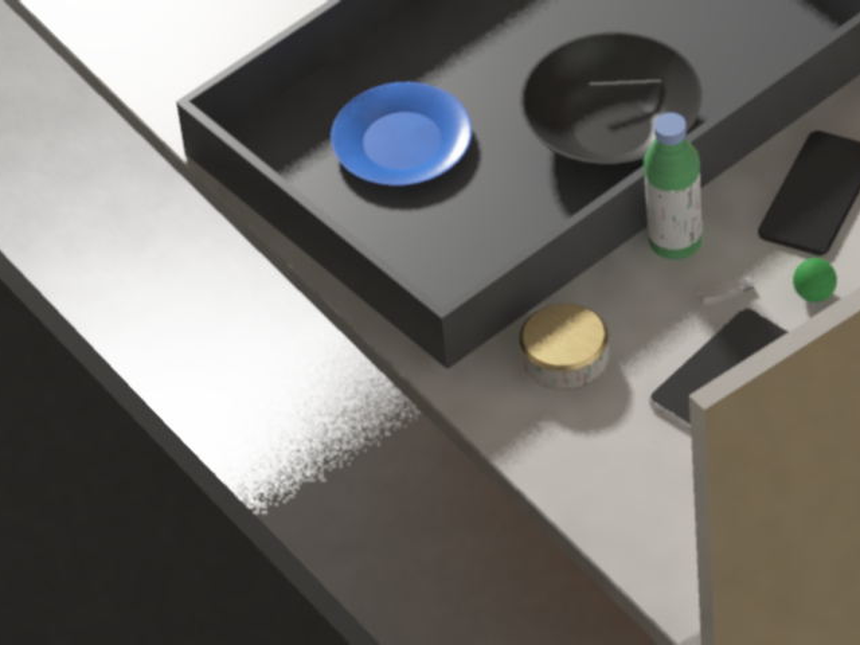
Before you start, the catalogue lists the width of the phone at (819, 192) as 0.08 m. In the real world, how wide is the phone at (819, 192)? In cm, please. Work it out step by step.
Real size = 8.0 cm (given)
There's nothing to calculate: the width is 8.0 cm.
